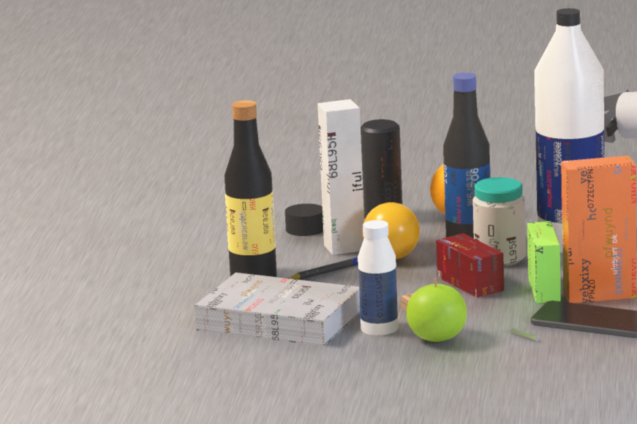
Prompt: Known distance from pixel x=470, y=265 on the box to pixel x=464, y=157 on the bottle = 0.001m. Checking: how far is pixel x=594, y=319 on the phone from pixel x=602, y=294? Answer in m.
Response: It's about 0.08m.

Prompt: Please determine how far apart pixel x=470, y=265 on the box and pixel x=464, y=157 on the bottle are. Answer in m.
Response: 0.001m can't be right. It looks like about 0.18m.

